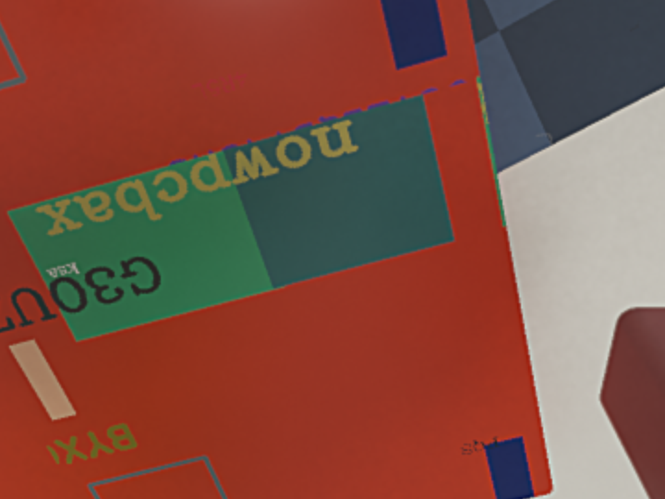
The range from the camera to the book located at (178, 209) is 178 mm.
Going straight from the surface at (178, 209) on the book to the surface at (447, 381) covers 85 mm.
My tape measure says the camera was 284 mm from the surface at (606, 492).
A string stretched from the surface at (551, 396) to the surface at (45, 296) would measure 160 mm.
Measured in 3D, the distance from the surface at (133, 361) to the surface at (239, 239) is 49 mm.
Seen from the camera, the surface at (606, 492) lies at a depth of 284 mm.
